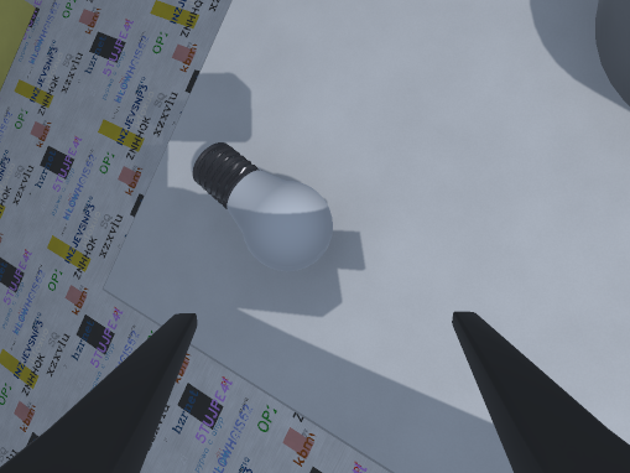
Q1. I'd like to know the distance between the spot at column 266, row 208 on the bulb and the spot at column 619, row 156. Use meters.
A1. 0.153 metres.

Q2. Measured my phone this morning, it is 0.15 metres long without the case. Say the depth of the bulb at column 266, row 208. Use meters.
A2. 0.19 metres.

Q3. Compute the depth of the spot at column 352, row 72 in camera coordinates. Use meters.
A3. 0.229 metres.

